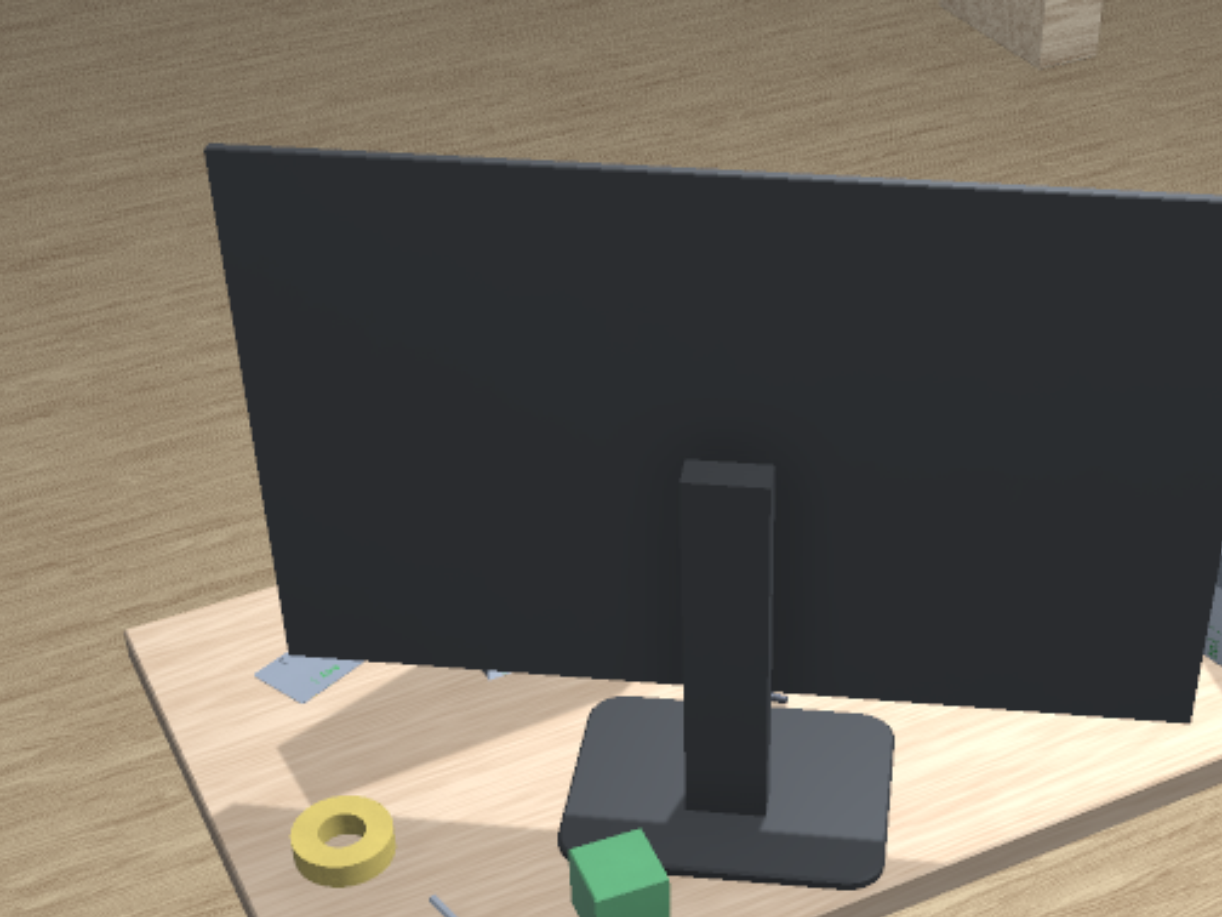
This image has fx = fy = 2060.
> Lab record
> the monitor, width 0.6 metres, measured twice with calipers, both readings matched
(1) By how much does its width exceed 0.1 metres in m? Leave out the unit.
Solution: 0.5
